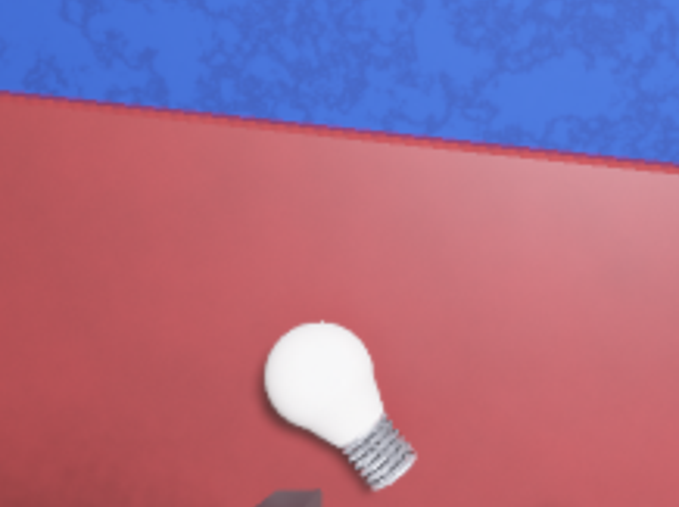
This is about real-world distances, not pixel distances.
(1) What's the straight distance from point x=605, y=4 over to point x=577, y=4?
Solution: approximately 1 inch
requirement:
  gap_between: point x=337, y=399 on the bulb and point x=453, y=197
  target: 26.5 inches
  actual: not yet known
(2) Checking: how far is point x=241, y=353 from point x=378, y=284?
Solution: approximately 1.8 inches
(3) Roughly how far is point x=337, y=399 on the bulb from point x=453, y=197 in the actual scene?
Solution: approximately 2.7 inches
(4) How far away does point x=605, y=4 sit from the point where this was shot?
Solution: approximately 34.7 inches
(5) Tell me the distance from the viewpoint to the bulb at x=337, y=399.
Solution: approximately 11.1 inches
